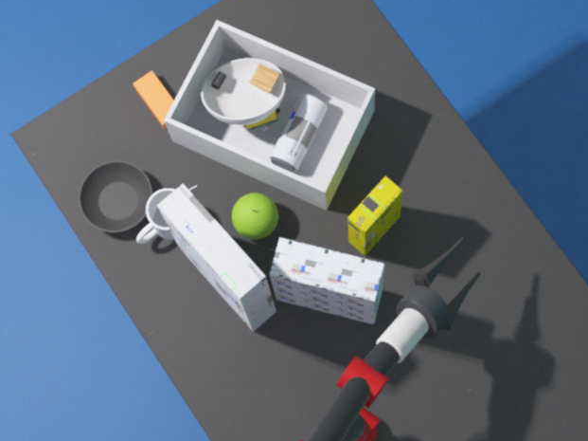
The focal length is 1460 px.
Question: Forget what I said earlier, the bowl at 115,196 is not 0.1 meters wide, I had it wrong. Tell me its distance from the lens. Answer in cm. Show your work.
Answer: Physical span ≈ 11.7 cm
Opposite edges: (80, 186), (145, 205)
Span in the image = sqrt((145 - 80)^2 + (205 - 186)^2) = 68 px
Distance from the camera = focal length * physical span / span in the image = 1460 * 11.7 / 68 = 251.2 cm
